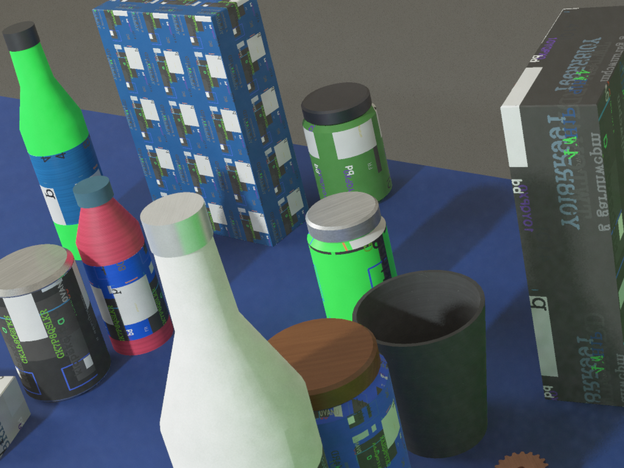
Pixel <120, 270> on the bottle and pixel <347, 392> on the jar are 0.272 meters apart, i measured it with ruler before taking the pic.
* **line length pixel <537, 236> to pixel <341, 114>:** 0.269 meters.
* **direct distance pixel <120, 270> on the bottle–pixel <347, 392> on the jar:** 0.272 meters.
